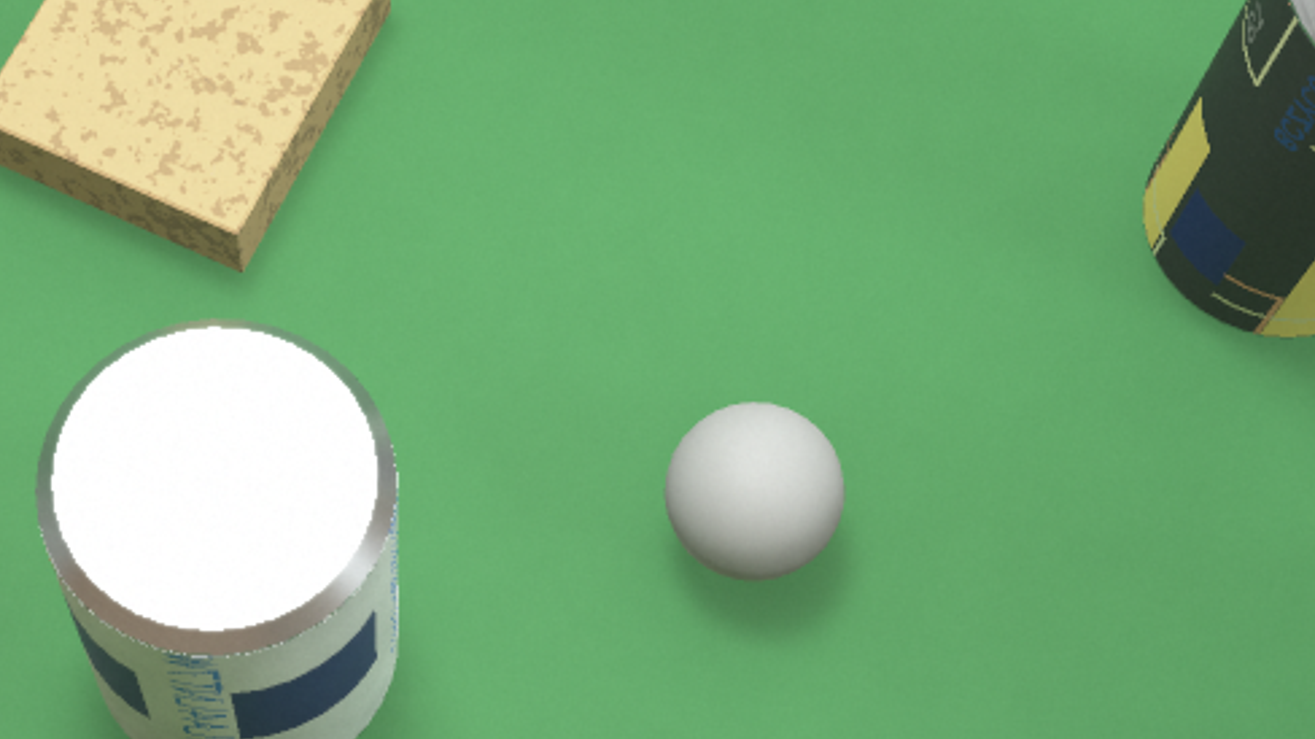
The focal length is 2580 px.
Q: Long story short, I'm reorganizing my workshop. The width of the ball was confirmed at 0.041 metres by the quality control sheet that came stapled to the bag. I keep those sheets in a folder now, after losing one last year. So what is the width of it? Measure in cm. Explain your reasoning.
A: Actual span ≈ 4.1 cm (as stated)
There's nothing to calculate: the width is 4.1 cm.
